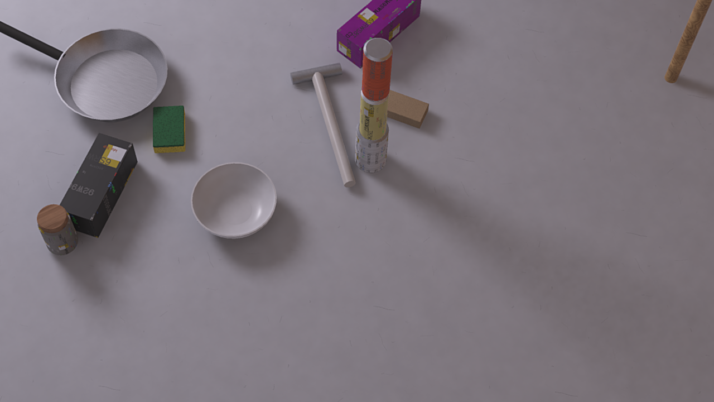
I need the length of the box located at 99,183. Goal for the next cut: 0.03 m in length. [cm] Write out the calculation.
Depth ≈ 234.4 cm
Edge pixels: (74, 229), (121, 139)
Apparent size = sqrt((121 - 74)^2 + (229 - 139)^2) = 102 px
Focal length ≈ 1170 px
True size = depth * apparent size / focal length = 234.4 * 102 / 1170 = 20.4 cm
